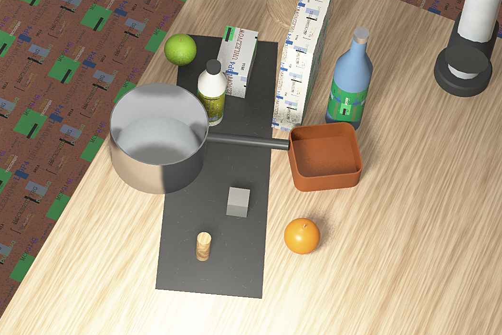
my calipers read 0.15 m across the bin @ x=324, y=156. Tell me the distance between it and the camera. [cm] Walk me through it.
Physical size = 15.0 cm (given)
Opposite edges: (289, 160), (360, 153)
Size in the image = sqrt((360 - 289)^2 + (160 - 153)^2) = 71 px
Focal length ≈ 1610 px
Depth = focal length * physical size / size in the image = 1610 * 15.0 / 71 = 340.1 cm
